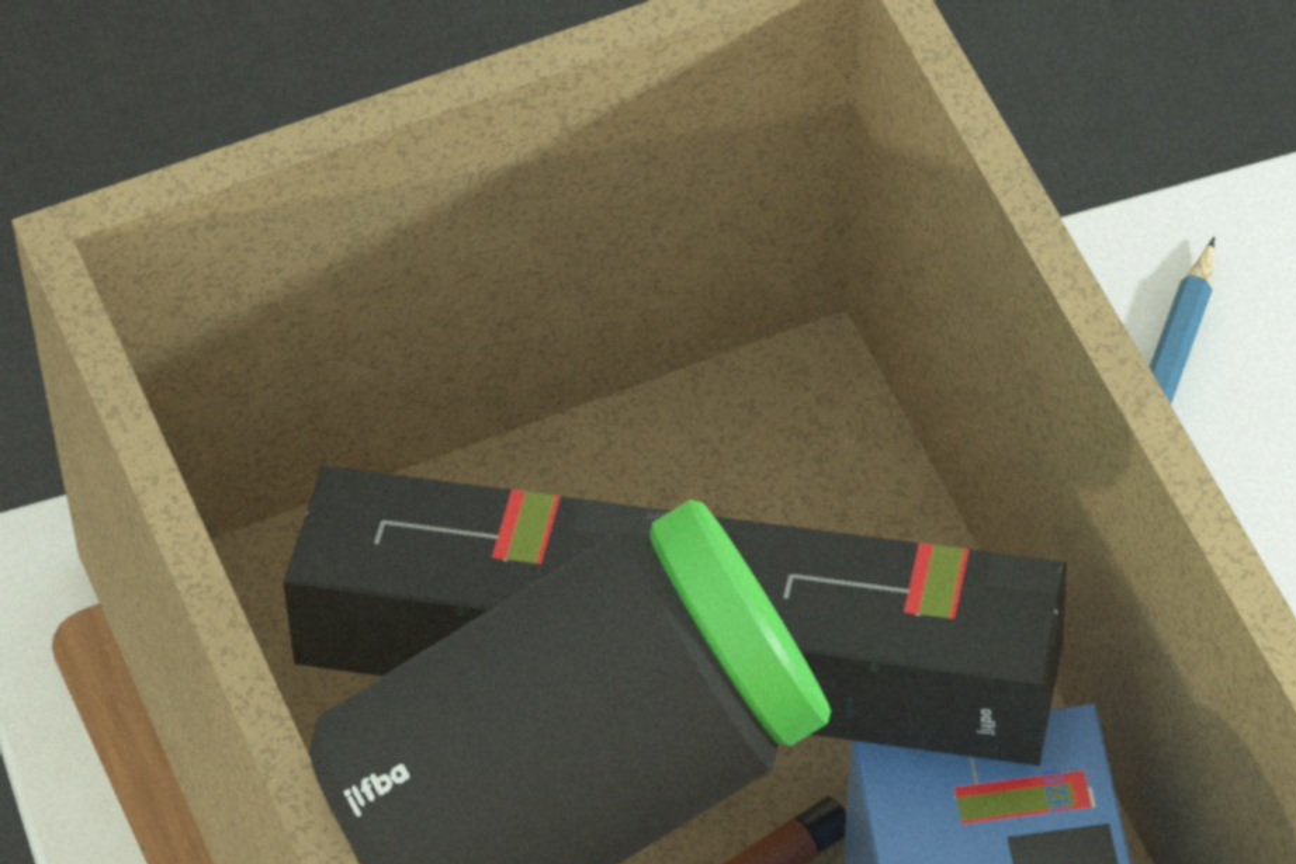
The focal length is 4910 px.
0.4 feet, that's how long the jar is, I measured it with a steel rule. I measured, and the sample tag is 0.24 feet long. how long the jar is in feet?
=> 0.4 feet
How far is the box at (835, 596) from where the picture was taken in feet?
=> approximately 4.4 feet
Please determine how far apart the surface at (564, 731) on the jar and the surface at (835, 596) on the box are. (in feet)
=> approximately 0.5 feet
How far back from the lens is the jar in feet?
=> approximately 4 feet
